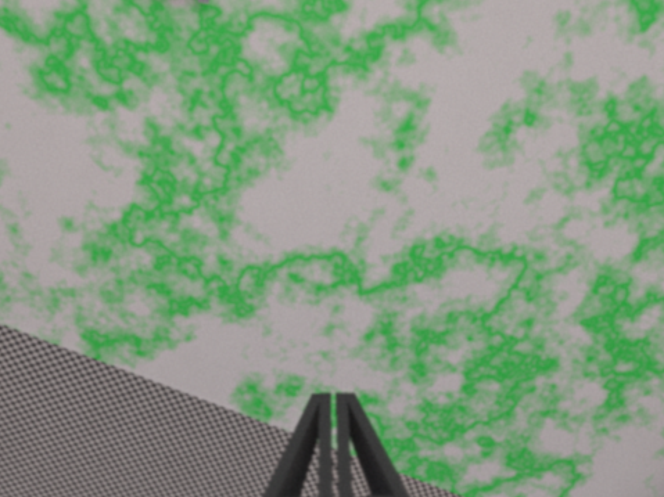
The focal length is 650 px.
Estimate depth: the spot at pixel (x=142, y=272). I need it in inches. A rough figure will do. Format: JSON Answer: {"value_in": 17}
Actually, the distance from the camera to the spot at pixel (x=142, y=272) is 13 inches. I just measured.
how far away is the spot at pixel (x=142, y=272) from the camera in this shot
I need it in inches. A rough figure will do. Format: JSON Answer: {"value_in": 13}
